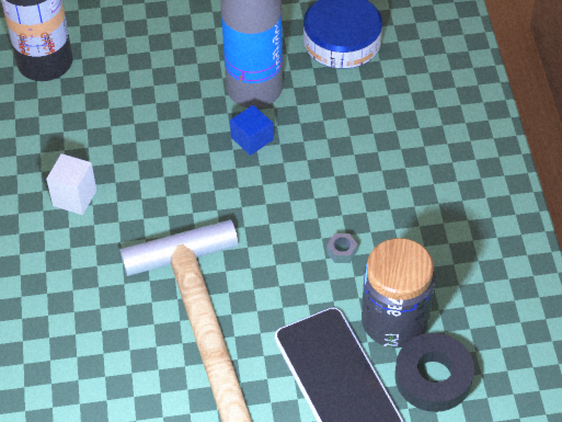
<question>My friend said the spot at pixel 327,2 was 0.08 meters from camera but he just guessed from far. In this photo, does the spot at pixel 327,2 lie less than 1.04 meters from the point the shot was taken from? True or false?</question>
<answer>false</answer>
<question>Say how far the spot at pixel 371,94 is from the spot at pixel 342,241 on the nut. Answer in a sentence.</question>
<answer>It's about 0.19 meters.</answer>
